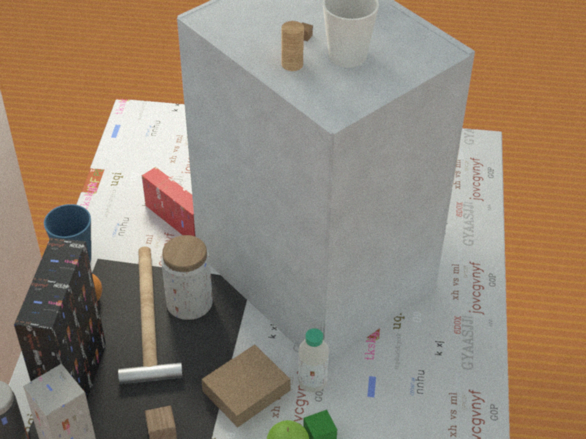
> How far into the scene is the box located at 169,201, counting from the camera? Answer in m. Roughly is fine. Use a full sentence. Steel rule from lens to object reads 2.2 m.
The box located at 169,201 sits 2.2 m from the camera.
